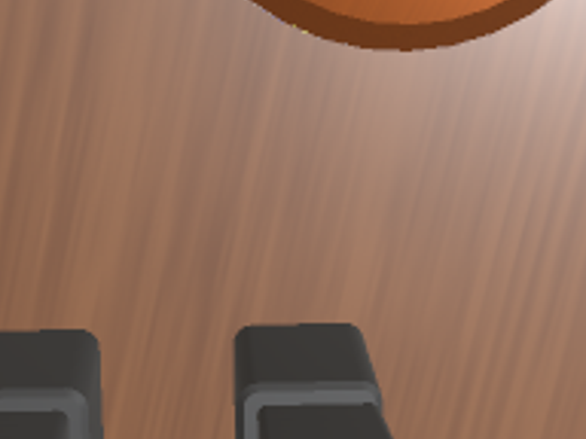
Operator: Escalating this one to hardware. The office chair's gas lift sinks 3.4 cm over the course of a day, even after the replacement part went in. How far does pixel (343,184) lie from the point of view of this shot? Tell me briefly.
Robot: 33.8 cm.
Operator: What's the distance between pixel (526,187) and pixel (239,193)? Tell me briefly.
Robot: approx 6.1 cm
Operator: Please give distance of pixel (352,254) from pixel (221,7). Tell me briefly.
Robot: Roughly 5.9 cm.
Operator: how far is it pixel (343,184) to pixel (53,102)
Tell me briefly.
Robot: Around 6.3 cm.
